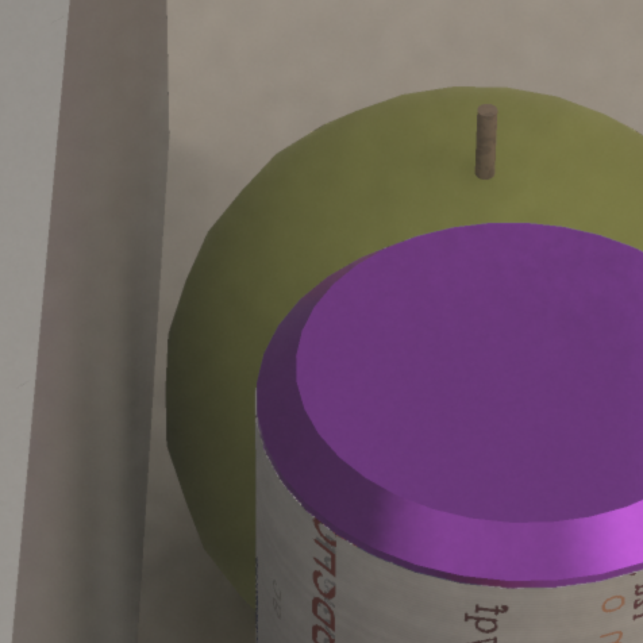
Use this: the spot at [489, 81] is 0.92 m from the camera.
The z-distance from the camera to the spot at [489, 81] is 0.92 m.
